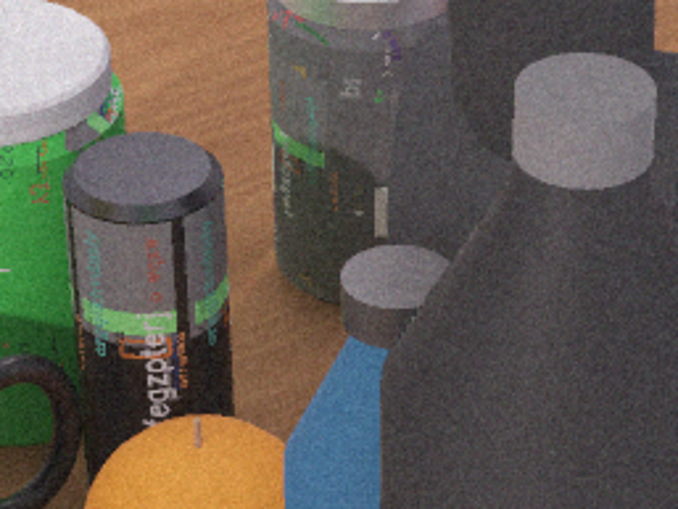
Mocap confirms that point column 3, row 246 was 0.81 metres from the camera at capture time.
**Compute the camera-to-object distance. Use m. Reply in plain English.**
It's 0.81 metres, as stated.

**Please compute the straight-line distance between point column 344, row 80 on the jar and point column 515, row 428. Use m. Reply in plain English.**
0.365 metres

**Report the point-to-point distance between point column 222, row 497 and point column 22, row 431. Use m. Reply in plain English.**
0.127 metres

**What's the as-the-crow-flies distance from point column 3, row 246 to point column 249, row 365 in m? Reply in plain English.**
Straight line: 0.117 metres.

